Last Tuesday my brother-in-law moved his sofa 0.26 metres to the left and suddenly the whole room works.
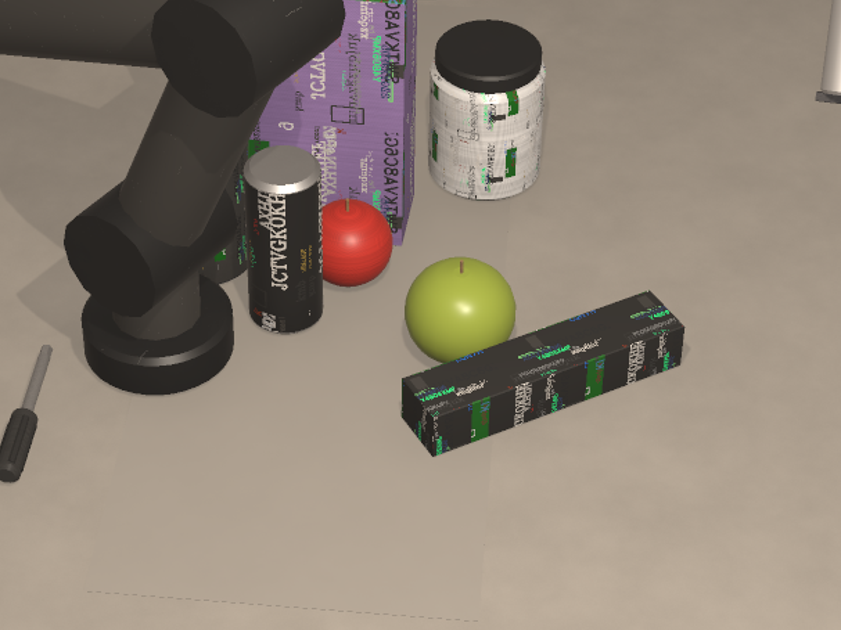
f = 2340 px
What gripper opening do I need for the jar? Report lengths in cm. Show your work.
Distance ≈ 173.1 cm
Opposite edges: (430, 108), (543, 111)
Size in the image = sqrt((543 - 430)^2 + (111 - 108)^2) = 113 px
Physical size = distance * size in the image / focal length = 173.1 * 113 / 2340 = 8.4 cm
